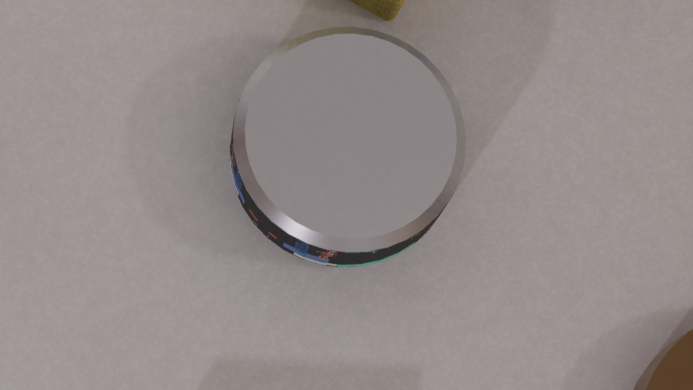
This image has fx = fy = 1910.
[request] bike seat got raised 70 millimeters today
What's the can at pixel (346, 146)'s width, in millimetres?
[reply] ~84 millimeters
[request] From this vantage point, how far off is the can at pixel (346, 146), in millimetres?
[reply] ~690 millimeters
